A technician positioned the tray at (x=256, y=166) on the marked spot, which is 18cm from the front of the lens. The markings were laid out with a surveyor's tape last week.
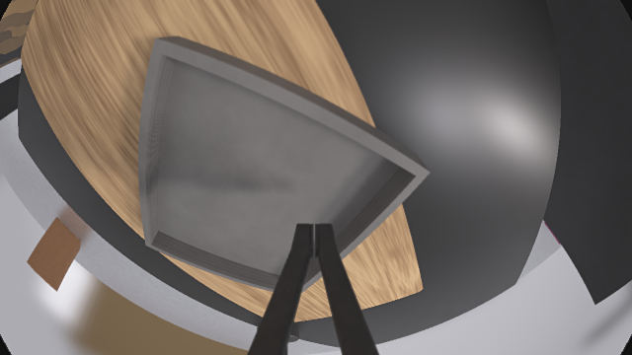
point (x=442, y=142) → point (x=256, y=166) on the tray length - 17cm
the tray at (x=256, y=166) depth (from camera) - 18cm
